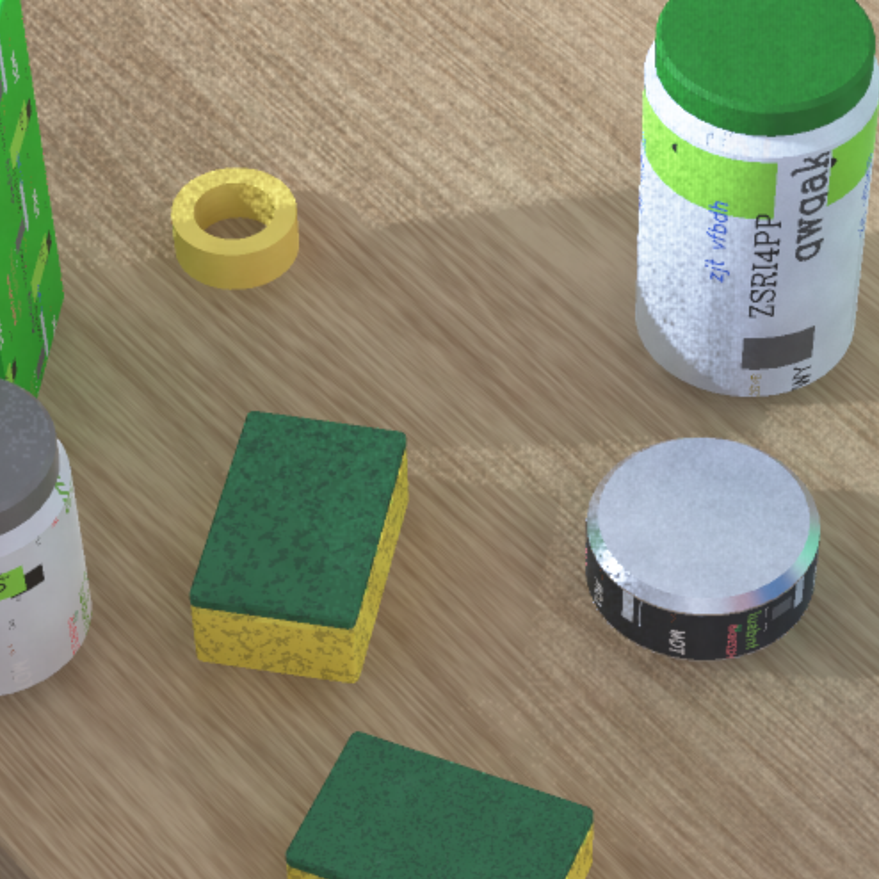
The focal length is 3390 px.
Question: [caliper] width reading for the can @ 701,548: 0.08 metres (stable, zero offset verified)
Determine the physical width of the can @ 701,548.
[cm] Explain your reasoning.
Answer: True span = 8.0 cm, as given
So the width is 8.0 cm.
